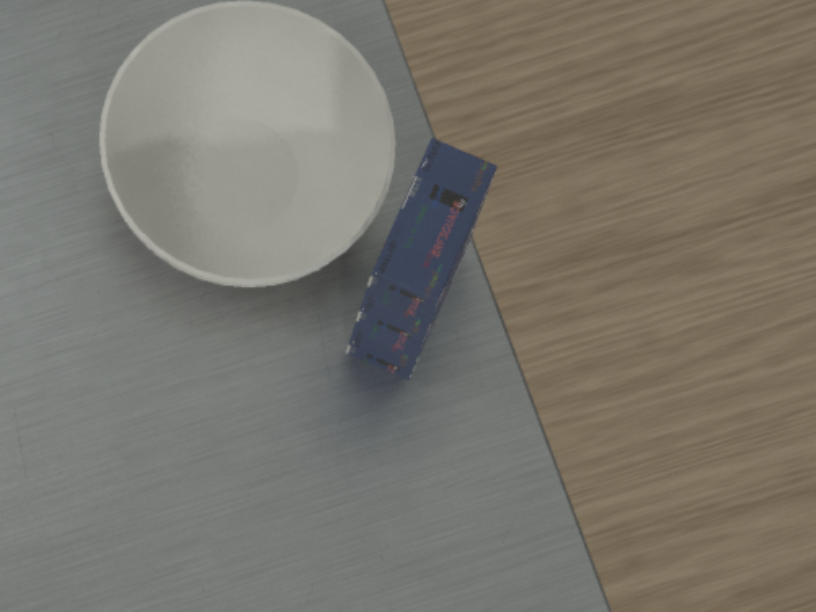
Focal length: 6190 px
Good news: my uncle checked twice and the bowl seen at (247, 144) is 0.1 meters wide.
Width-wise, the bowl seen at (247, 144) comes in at 0.1 meters.
